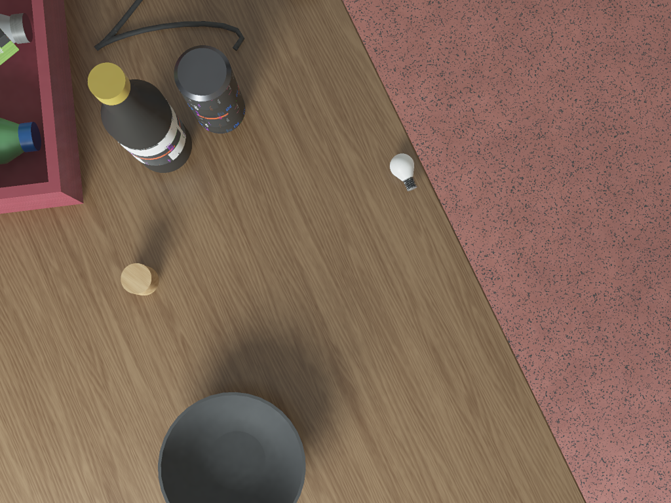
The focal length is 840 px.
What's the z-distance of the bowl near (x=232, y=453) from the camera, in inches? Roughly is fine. 34 inches.
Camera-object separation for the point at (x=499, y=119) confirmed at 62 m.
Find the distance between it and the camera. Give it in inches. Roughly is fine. About 62 inches, going by the photo. Is 62 m a typo?
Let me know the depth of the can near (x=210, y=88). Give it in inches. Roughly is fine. 30 inches.
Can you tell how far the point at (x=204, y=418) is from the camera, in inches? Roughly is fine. 34 inches.
